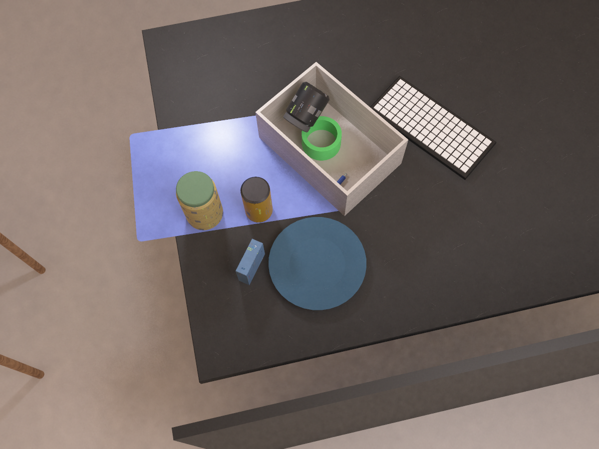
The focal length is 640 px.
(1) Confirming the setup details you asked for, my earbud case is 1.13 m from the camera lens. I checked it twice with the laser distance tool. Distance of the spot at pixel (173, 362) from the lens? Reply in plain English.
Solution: Roughly 2.22 m from the viewpoint.
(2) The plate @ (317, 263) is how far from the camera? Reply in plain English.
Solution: 1.48 m from the camera.
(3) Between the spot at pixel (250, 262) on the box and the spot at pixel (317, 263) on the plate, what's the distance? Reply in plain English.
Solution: Roughly 0.17 m in a straight line.
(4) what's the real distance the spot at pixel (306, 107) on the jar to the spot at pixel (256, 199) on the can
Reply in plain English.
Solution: About 0.25 m.
